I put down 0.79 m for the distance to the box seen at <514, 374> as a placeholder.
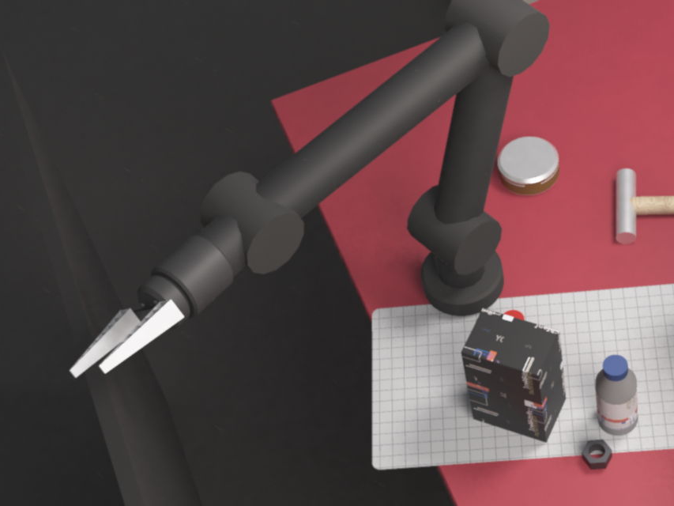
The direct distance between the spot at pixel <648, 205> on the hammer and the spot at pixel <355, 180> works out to 0.42 m.
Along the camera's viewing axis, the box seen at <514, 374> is 1.89 m out.
